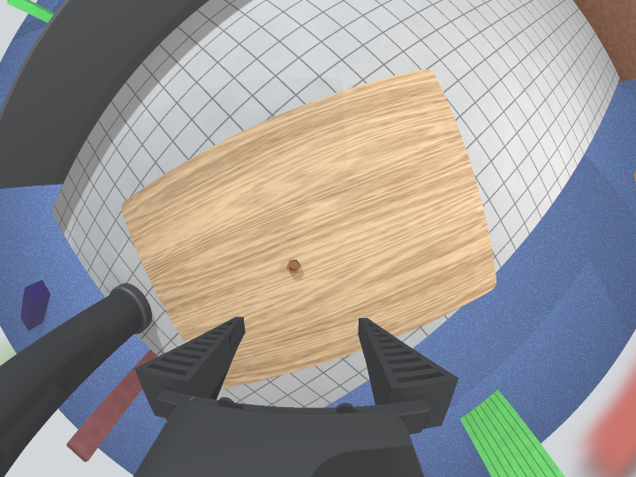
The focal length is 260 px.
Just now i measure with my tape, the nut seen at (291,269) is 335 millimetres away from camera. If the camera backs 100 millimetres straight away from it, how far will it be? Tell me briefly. Going by the figure you gave, it's 435 millimetres.
